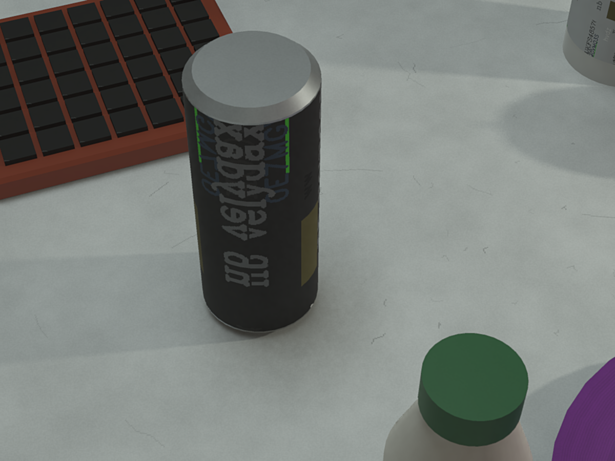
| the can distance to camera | 43.9 centimeters |
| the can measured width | 5.1 centimeters |
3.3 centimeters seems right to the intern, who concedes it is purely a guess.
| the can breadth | 5.1 centimeters |
